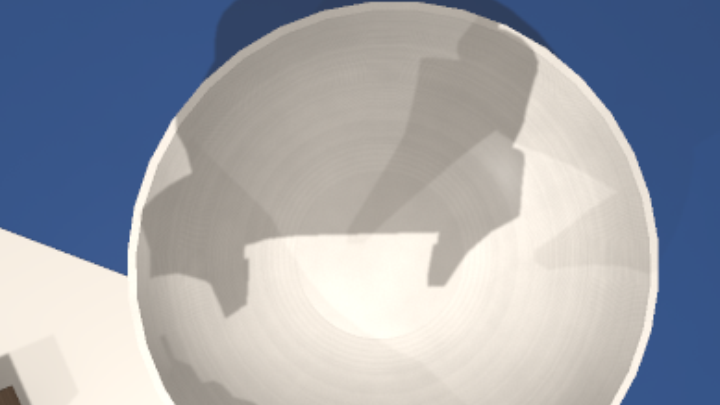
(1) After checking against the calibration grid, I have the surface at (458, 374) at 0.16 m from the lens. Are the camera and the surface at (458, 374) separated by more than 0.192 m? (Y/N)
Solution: N
